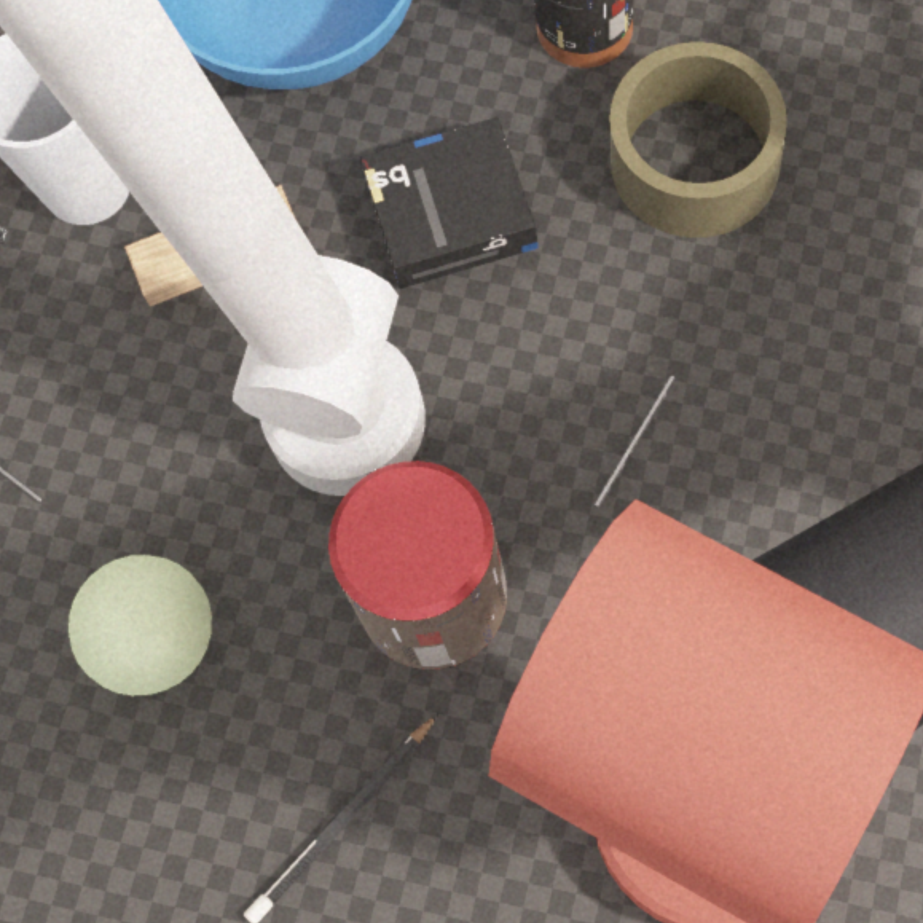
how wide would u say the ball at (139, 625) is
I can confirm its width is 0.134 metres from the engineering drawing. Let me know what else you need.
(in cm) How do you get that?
Actual span ≈ 13.4 cm (from the question)
No estimate is needed, so the answer is 13.4 cm.
